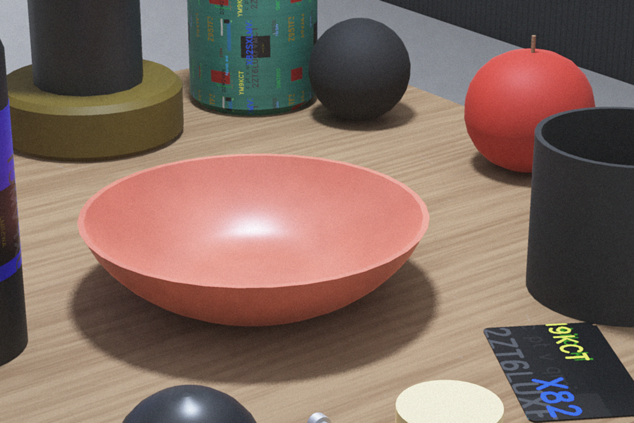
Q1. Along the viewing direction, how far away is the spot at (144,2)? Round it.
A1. The camera is 479 centimeters from the spot at (144,2).

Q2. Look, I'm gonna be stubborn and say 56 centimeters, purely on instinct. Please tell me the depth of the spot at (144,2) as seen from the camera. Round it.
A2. 479 centimeters from the camera.

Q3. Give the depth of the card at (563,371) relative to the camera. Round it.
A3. Maybe 65 centimeters.

